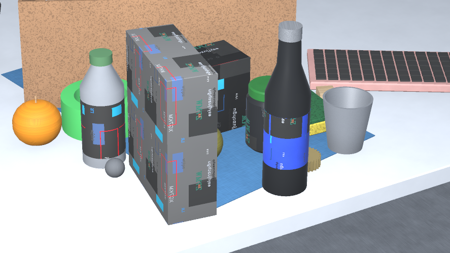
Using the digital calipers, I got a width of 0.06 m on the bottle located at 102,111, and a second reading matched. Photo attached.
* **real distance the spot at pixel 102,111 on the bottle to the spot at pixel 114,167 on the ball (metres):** 0.08
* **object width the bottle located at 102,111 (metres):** 0.06
